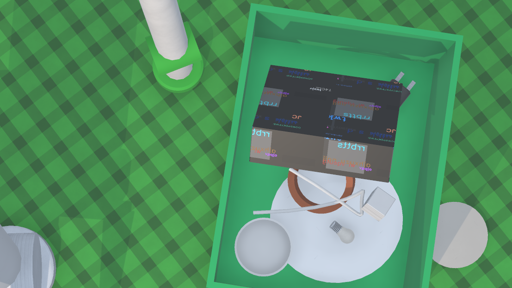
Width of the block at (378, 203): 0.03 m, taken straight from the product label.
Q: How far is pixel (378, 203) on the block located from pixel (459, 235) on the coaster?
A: 0.2 m
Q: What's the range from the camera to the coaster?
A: 1.99 m
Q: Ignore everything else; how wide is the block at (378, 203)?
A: 0.03 m
